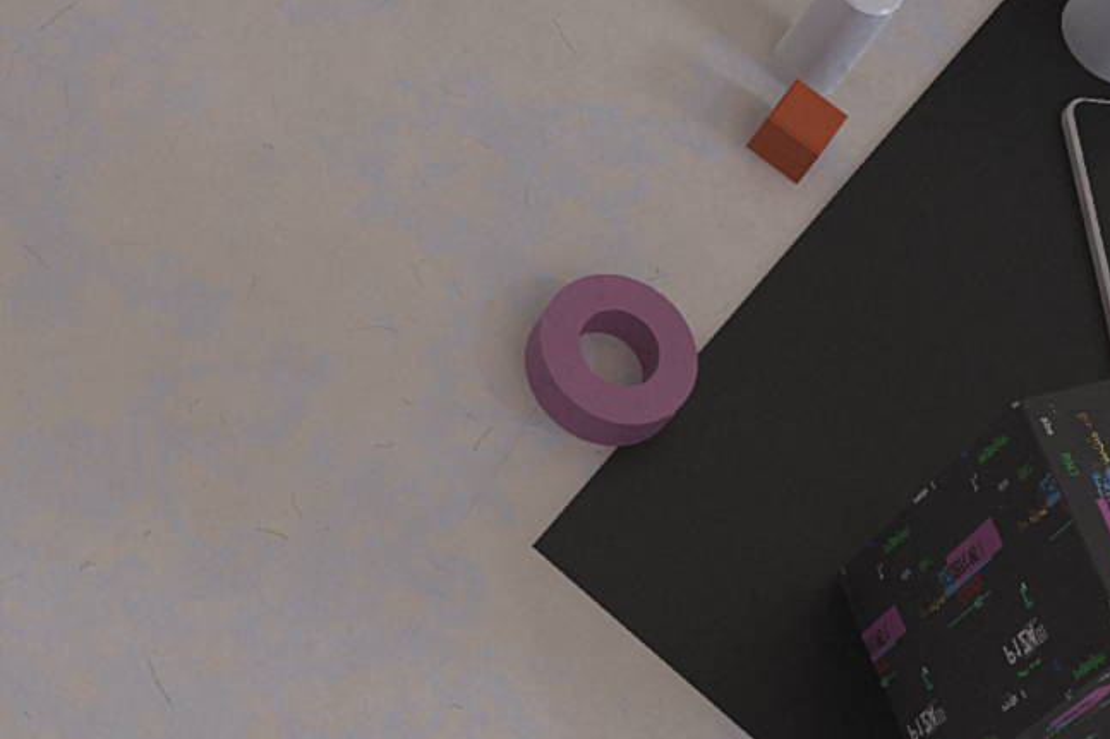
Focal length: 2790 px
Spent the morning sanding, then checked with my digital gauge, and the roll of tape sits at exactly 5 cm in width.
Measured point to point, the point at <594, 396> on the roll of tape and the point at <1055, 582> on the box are 15.8 cm apart.
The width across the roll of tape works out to 5 cm.
